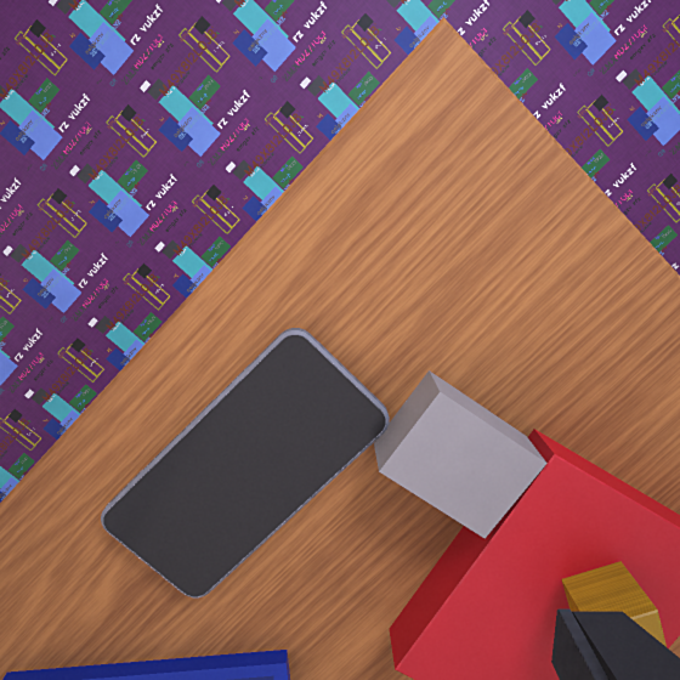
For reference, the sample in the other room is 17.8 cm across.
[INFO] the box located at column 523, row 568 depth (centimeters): 32.9
